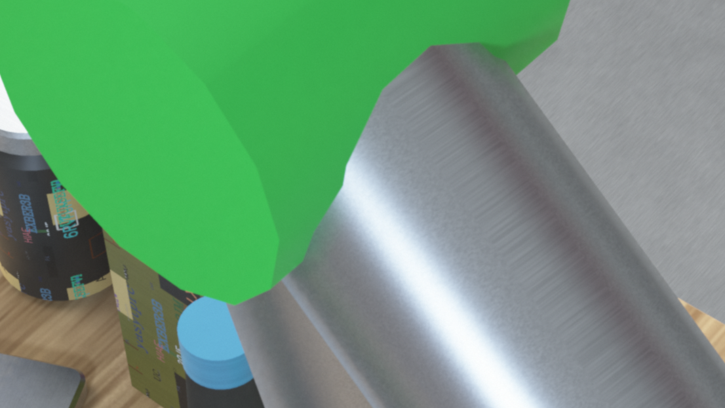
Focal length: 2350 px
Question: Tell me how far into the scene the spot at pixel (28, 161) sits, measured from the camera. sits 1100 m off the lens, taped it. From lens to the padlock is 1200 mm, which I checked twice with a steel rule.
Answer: That 1100 m doesn't fit this picture. I'd estimate 1056 mm.

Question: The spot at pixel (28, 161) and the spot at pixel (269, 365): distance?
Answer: Around 463 mm

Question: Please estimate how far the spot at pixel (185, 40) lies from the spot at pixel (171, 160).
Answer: Around 41 mm

